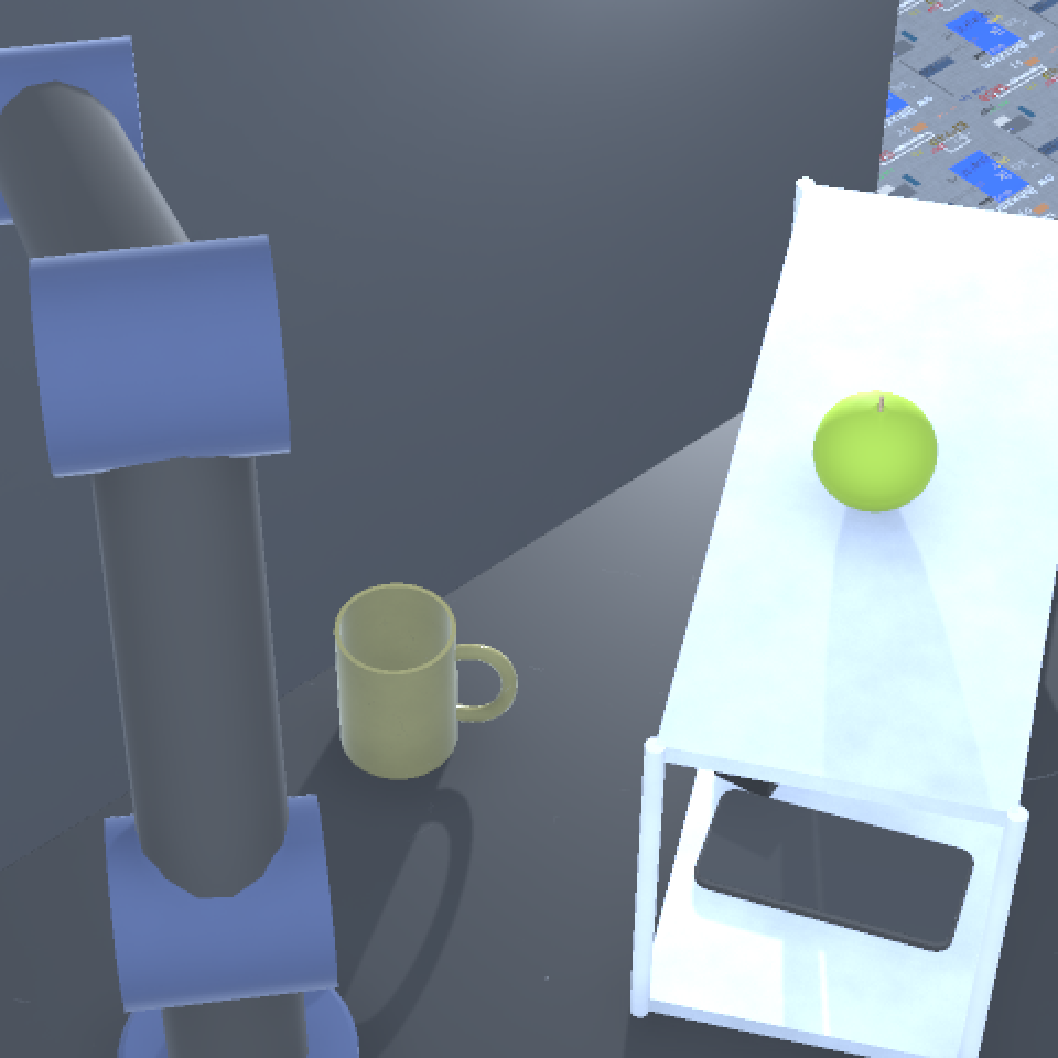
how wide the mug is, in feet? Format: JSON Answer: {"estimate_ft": 0.4}
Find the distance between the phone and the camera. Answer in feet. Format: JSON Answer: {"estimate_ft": 5.7}
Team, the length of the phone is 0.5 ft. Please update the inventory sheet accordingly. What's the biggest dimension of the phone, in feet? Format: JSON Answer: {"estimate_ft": 0.5}
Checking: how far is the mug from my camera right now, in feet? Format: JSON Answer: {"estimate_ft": 5.9}
